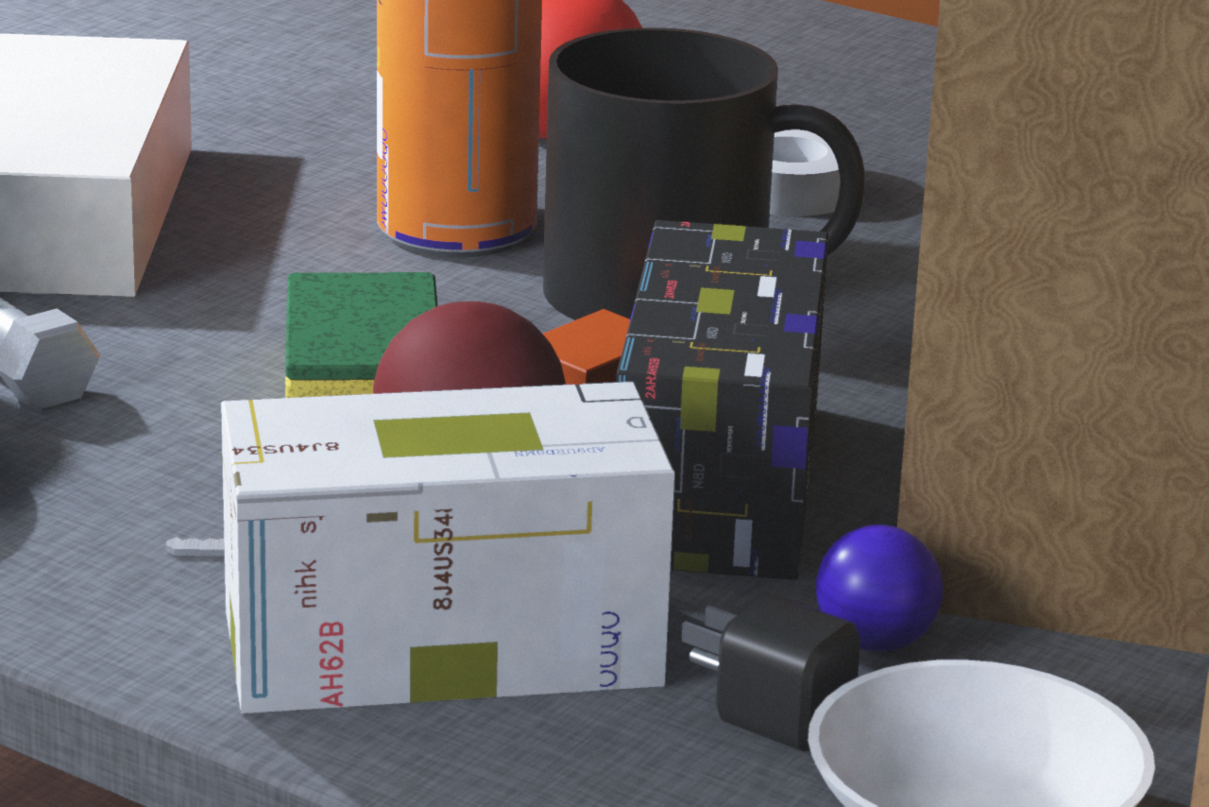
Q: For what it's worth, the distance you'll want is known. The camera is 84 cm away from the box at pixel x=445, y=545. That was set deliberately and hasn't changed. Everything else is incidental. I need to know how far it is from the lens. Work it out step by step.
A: Distance: about 84.0 cm (your figure)
No estimate is needed, so the answer is 84.0 cm.
